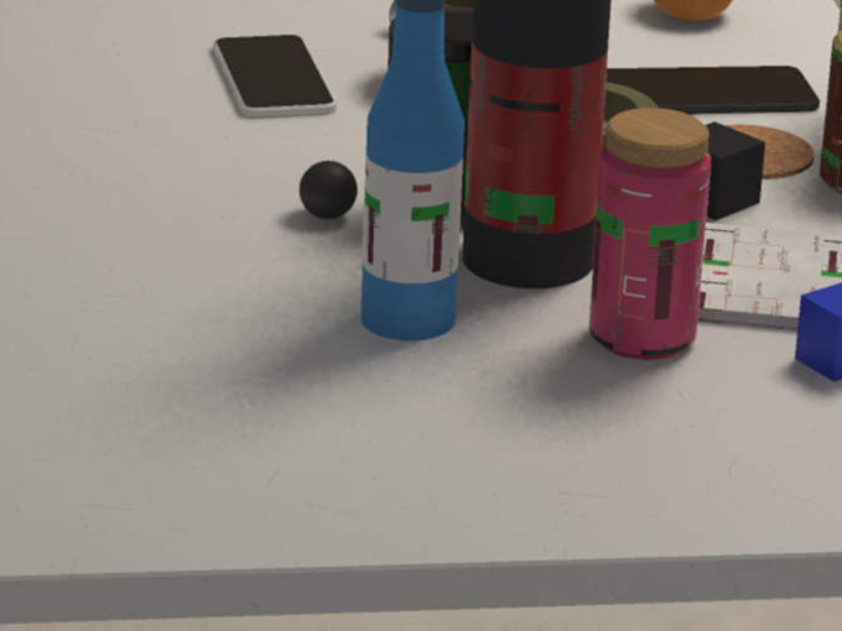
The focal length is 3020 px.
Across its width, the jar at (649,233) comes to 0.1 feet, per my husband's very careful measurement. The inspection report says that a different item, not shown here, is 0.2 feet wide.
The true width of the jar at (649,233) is 0.1 feet.
